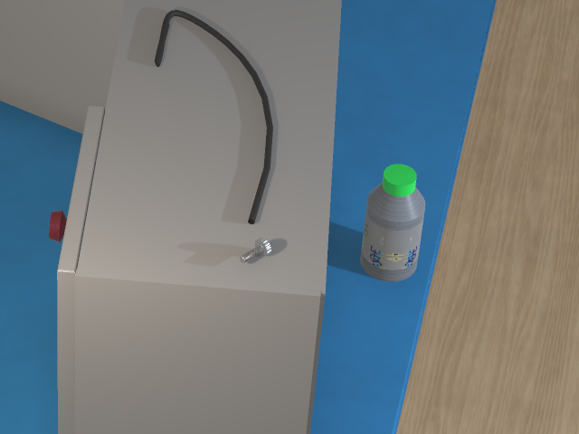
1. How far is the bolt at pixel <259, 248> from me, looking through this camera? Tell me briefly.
Its depth is about 1.74m.
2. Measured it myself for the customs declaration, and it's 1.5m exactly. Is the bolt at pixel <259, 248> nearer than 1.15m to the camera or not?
no
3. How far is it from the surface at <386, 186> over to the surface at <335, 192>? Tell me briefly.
0.13m
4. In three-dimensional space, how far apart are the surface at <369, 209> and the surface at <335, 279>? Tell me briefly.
It comes to 0.07m.
